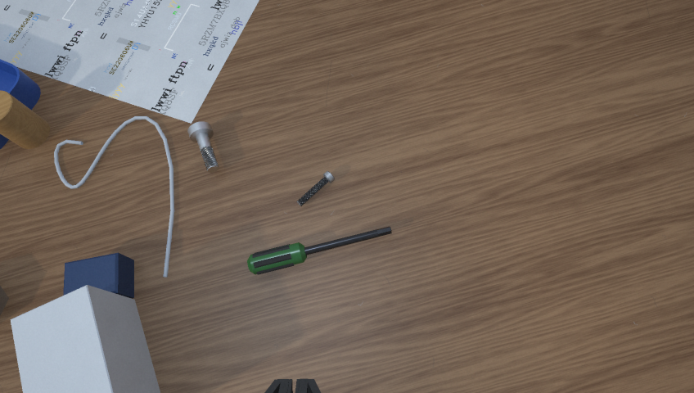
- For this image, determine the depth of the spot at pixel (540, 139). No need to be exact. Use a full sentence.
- The spot at pixel (540, 139) has a depth from the camera of 37 cm.
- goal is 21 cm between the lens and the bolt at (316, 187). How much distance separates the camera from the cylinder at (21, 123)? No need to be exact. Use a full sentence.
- The scene depth at the cylinder at (21, 123) is 38 cm.
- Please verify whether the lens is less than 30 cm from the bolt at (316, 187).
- no
